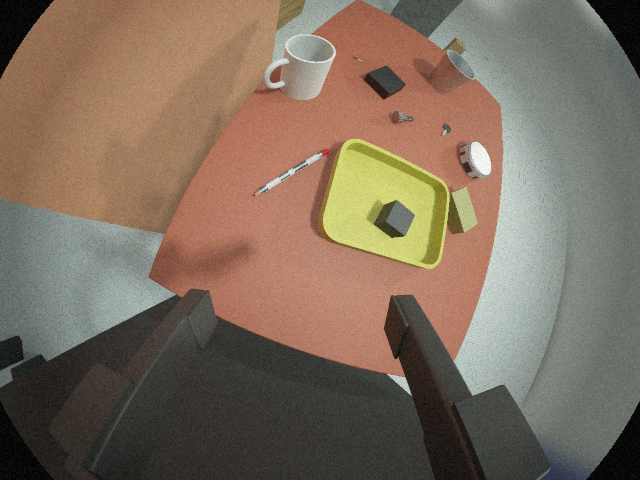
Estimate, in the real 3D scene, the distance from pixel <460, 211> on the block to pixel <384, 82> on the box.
27.8 cm
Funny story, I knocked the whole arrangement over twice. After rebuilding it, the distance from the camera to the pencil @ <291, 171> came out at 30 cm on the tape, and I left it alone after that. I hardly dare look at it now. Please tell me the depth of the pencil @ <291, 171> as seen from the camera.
30 cm
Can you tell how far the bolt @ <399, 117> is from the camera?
33.7 cm
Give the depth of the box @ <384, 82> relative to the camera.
33.4 cm
